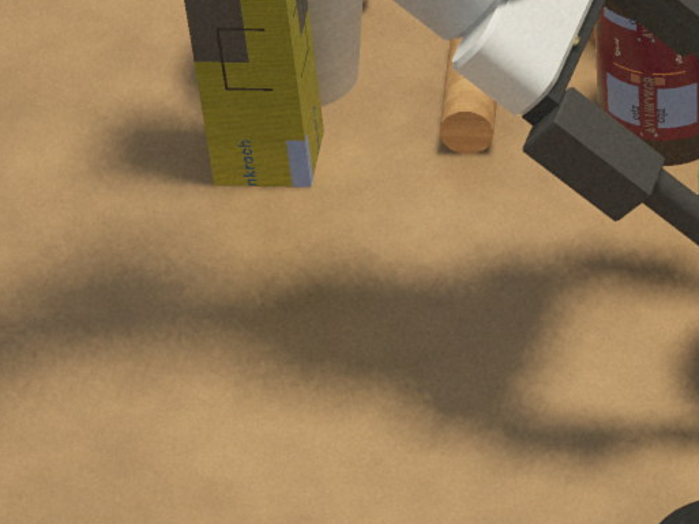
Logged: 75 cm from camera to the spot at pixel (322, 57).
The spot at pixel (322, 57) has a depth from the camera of 75 cm.
